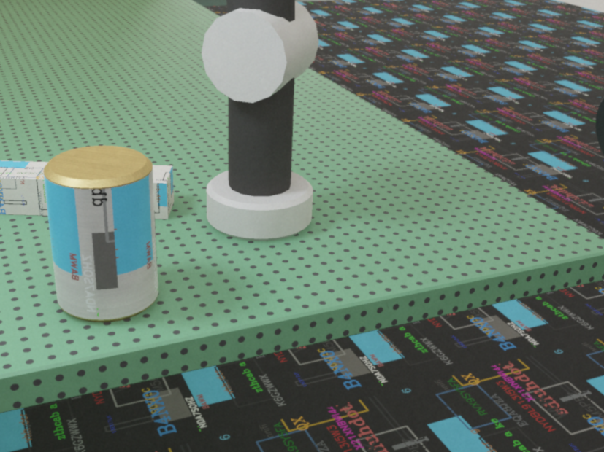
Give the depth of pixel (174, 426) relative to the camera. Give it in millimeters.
1480 millimeters
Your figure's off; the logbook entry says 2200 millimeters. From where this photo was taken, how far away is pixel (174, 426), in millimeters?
2200 millimeters
